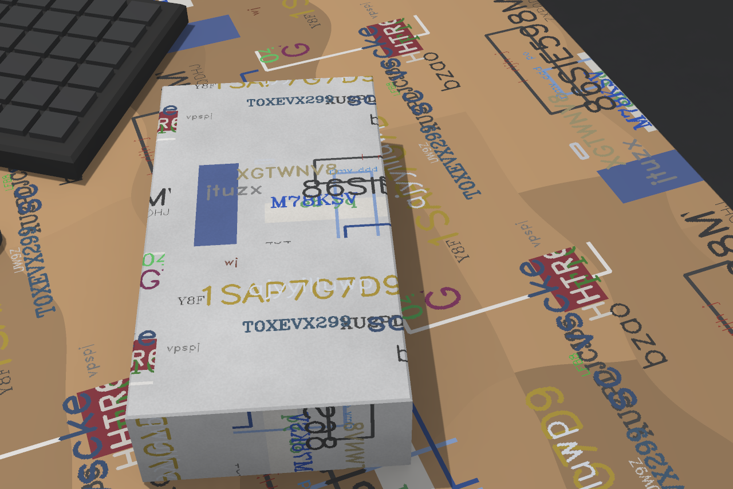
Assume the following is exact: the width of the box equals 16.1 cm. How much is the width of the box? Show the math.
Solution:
Physical size ≈ 16.1 cm (given)
So the width is 16.1 cm.
